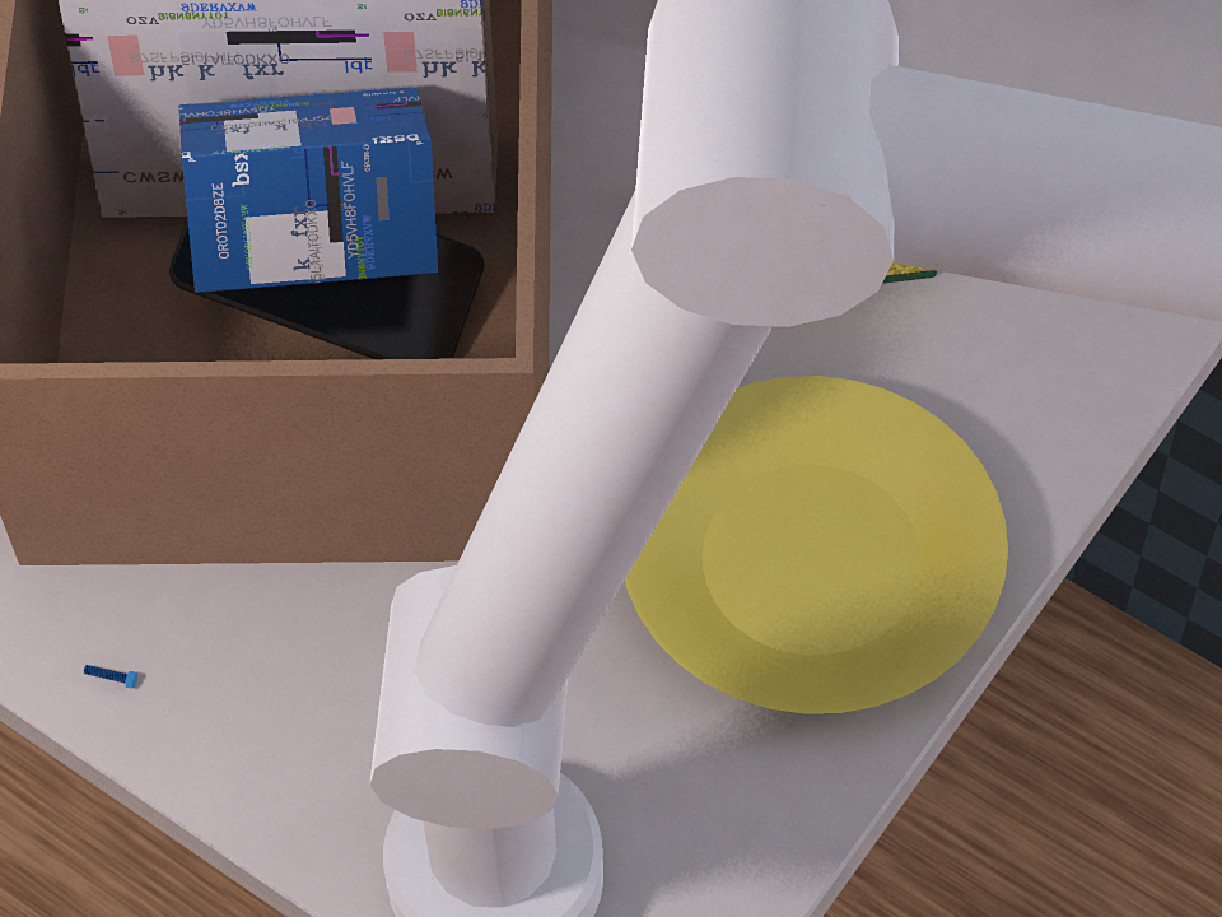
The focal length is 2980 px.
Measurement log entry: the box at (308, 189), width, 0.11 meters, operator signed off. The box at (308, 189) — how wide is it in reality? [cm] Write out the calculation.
Real span = 11.0 cm, as given
Answer: 11.0 cm
